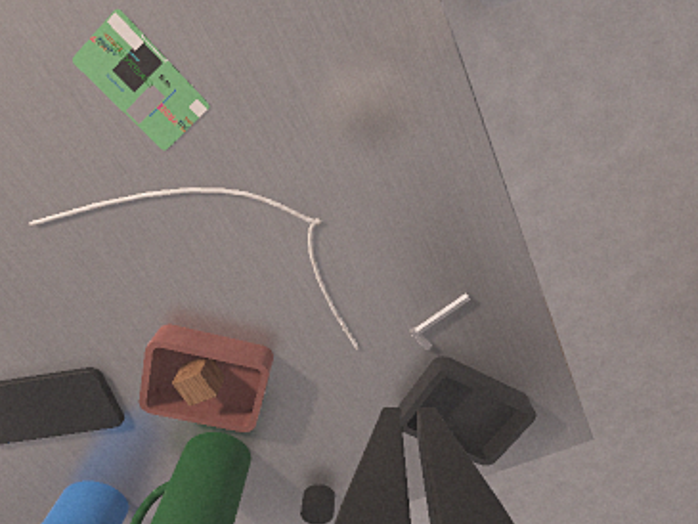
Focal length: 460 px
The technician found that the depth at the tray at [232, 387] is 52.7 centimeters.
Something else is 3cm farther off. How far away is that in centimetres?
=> 55.7cm
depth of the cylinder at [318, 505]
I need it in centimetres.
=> roughly 57.4cm
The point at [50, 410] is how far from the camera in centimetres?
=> roughly 53.9cm
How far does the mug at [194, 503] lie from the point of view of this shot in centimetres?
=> roughly 47.5cm
